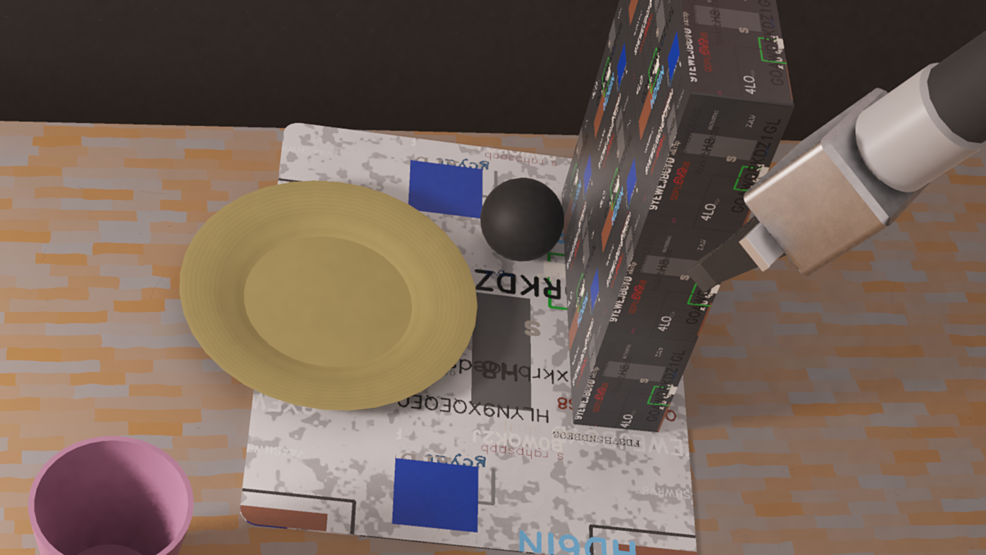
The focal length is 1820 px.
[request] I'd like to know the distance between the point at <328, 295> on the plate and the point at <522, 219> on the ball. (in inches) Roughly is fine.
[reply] Roughly 5 in.
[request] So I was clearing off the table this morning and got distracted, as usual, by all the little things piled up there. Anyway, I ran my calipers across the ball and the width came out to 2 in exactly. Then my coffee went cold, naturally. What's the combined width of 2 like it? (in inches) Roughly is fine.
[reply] 4 in.
